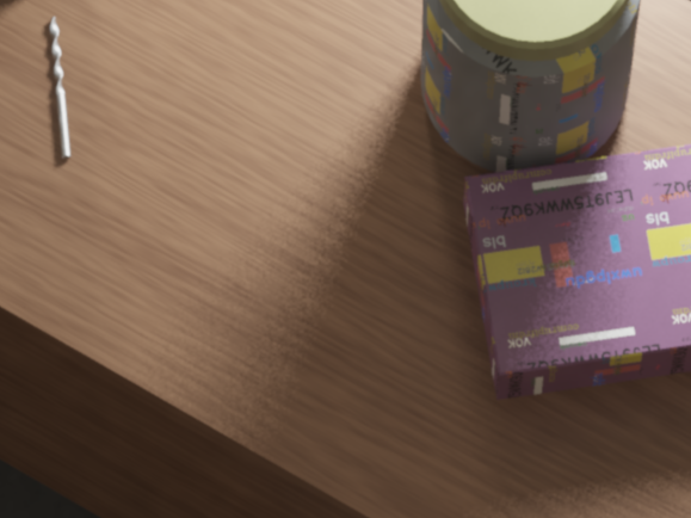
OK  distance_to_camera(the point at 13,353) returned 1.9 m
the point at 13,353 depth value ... 1.9 m
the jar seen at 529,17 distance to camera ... 1.8 m
